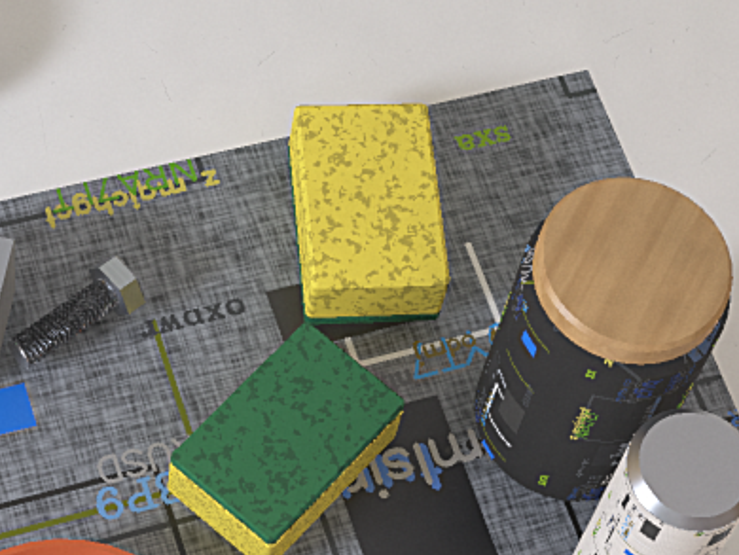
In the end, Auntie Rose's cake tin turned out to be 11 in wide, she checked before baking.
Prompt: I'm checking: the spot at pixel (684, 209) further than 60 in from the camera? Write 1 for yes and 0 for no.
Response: 0

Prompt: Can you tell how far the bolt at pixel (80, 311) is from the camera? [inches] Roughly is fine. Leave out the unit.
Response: 42

